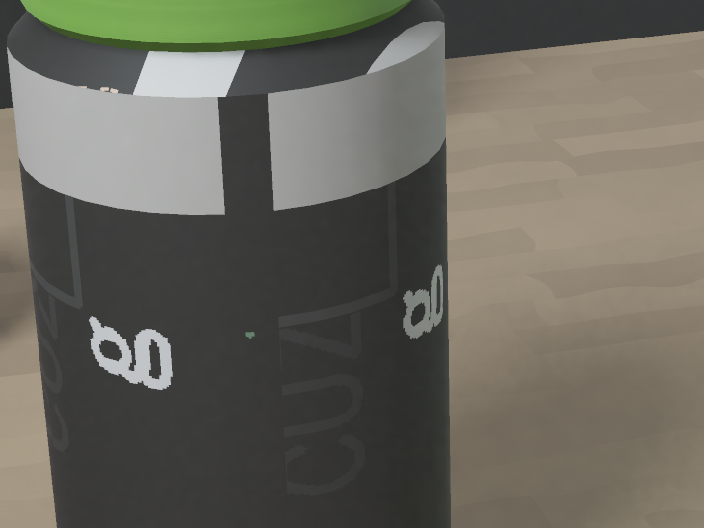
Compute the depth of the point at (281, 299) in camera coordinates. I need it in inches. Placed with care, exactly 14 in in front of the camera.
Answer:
14 in
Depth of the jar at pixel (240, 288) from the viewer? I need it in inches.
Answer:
approx. 13.9 in
